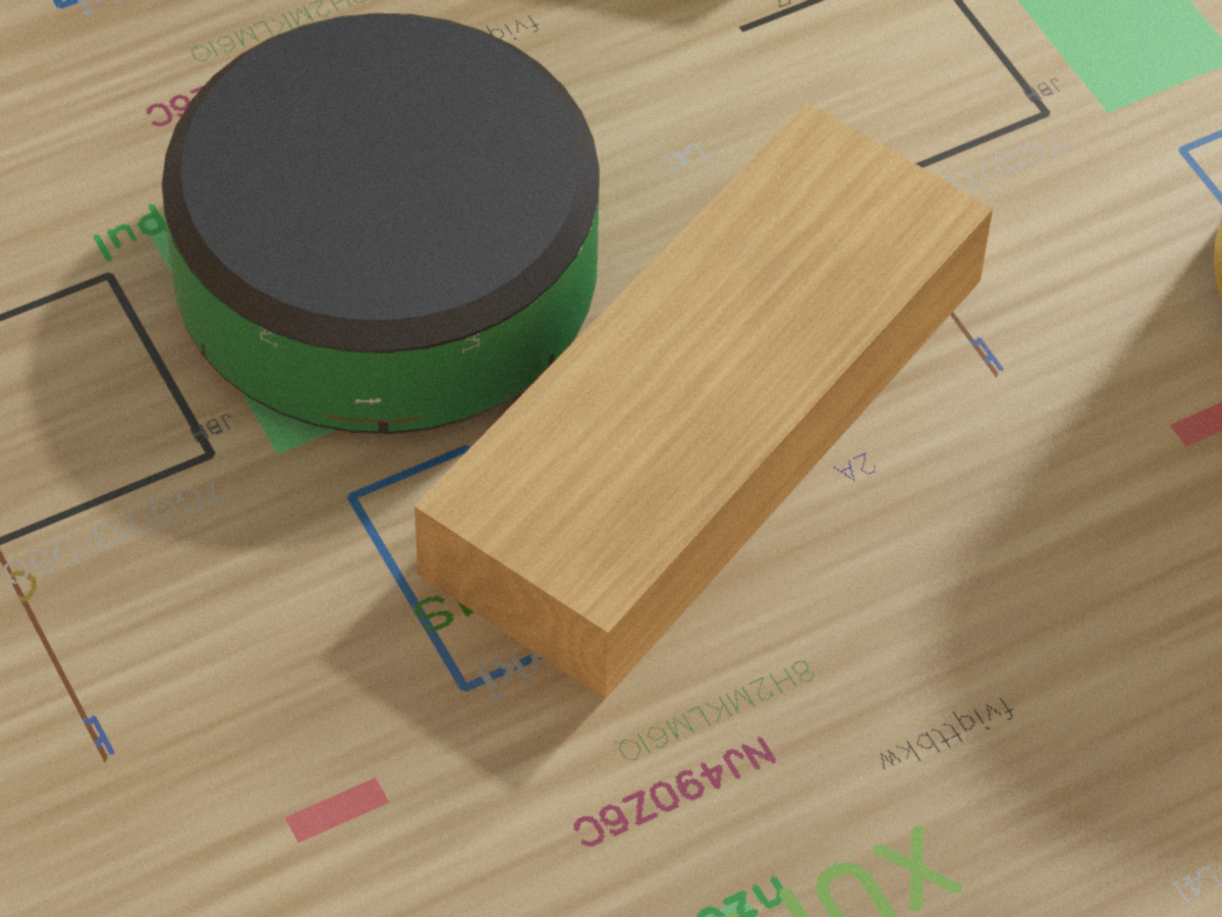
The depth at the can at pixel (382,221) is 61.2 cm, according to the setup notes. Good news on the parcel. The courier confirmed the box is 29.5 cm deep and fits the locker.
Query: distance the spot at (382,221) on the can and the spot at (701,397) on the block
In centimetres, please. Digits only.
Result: 6.3
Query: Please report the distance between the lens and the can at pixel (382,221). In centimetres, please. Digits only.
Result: 61.2
